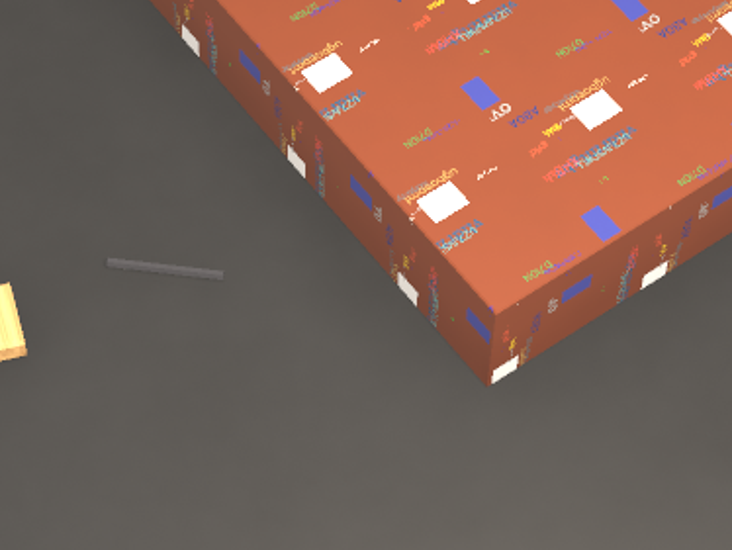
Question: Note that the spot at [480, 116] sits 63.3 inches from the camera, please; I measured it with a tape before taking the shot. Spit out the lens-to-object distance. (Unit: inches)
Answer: 63.3 inches.

